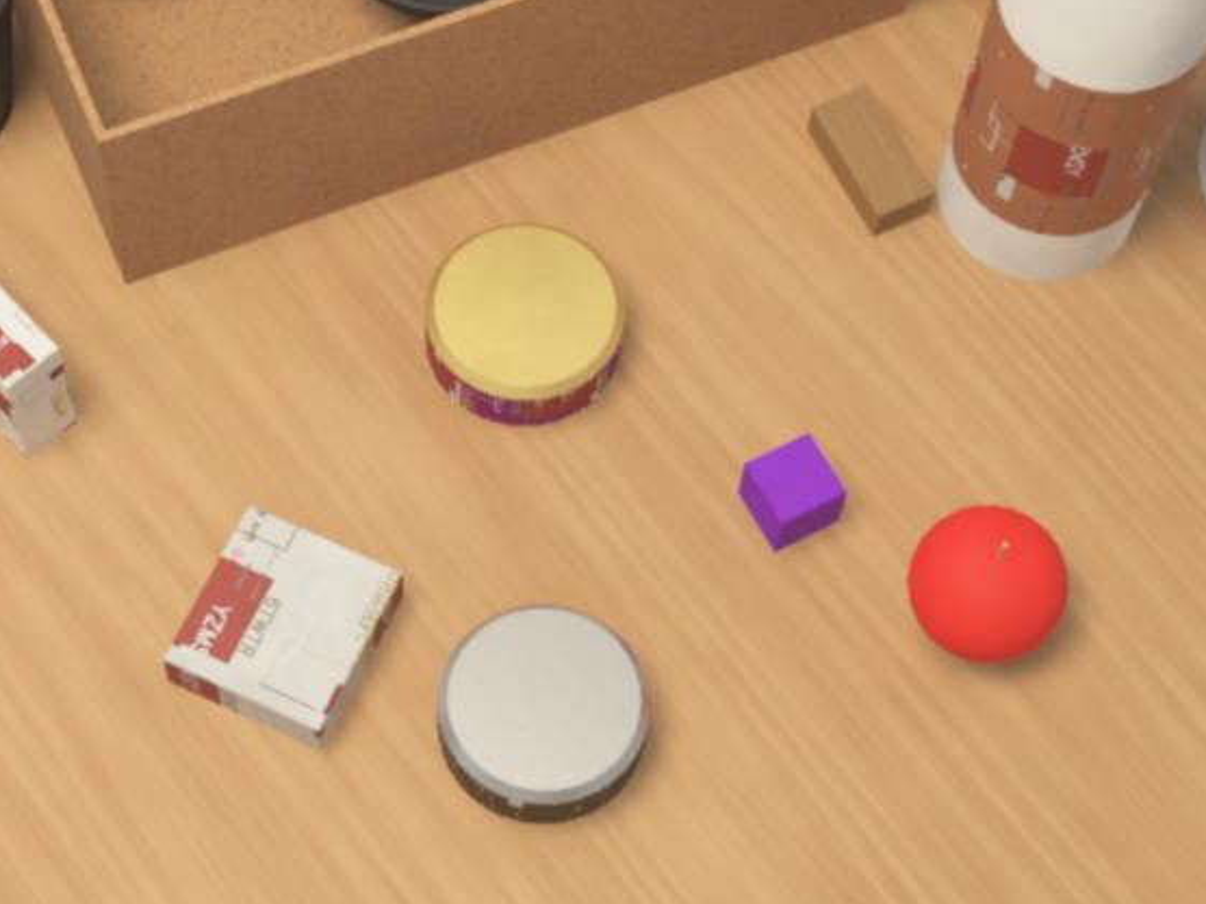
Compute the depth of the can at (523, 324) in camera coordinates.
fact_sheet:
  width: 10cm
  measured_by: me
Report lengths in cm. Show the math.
True size = 10.0 cm (your figure)
Opposite edges: (426, 325), (623, 325)
Size in pixels = 623 - 426 = 197 px
Focal length ≈ 2950 px
Distance from the camera = focal length * true size / size in pixels = 2950 * 10.0 / 197 = 149.7 cm
